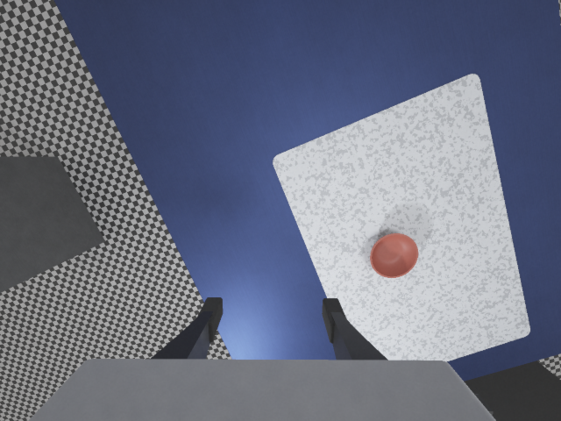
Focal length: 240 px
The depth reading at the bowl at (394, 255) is 413 mm.
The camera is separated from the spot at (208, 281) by 430 mm.
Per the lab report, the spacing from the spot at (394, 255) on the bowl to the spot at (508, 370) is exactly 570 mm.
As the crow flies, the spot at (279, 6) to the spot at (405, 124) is 248 mm.
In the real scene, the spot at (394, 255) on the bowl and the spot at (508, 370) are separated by 570 mm, point to point.
